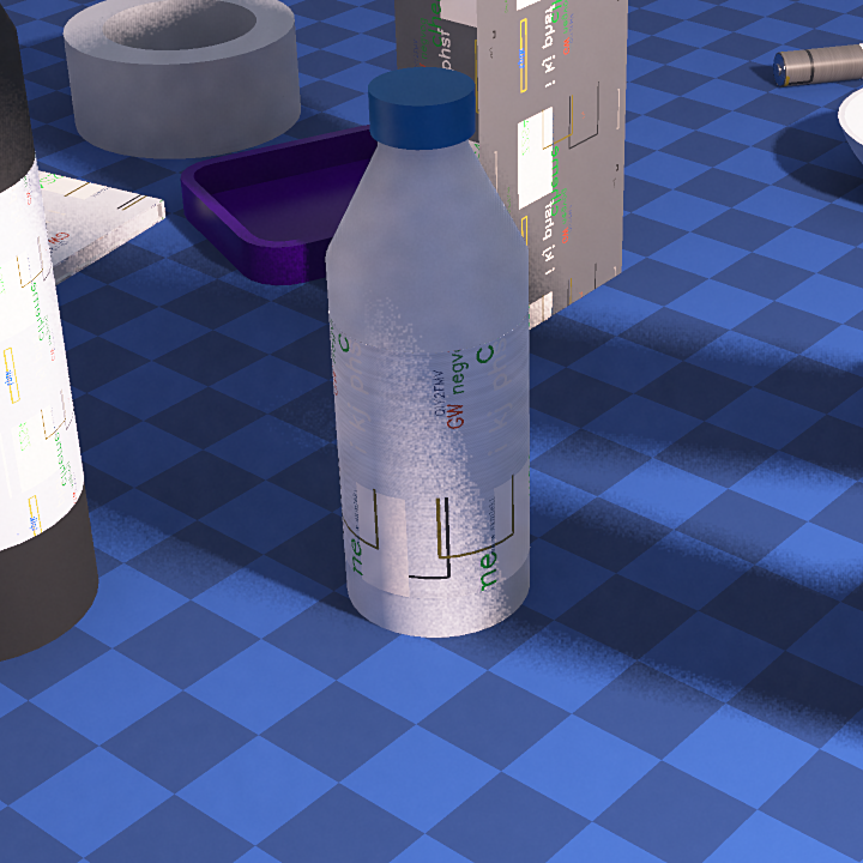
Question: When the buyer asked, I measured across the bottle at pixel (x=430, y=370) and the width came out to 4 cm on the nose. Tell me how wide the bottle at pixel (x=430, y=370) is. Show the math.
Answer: Physical size = 4.0 cm (your figure)
So the width is 4.0 cm.
